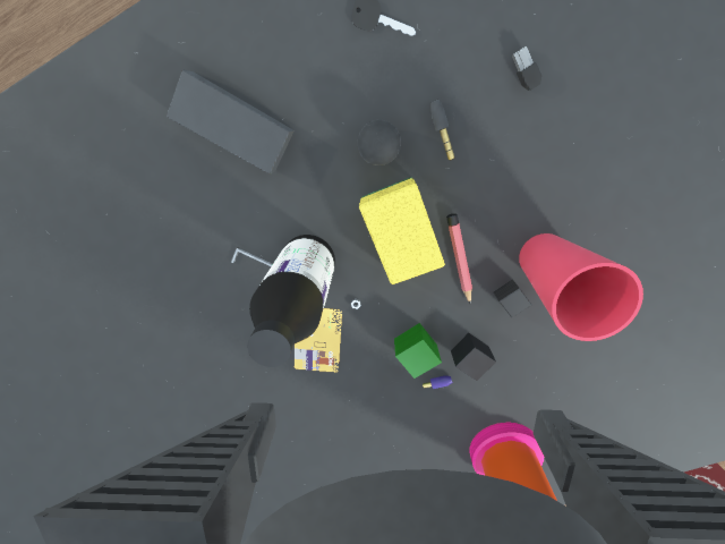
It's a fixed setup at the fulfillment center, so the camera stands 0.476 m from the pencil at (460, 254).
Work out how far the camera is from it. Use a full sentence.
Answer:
Relative to the camera, the pencil at (460, 254) sits at a depth of 0.476 m.
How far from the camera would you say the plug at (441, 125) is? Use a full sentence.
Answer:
Measured from the camera, the plug at (441, 125) is 0.419 m away.
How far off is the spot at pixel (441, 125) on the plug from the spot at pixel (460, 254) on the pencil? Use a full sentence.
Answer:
In the real scene, the spot at pixel (460, 254) on the pencil and the spot at pixel (441, 125) on the plug are separated by 0.15 m, point to point.
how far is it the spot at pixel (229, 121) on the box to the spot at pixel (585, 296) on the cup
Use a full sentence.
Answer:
A string stretched from the spot at pixel (229, 121) on the box to the spot at pixel (585, 296) on the cup would measure 0.424 m.
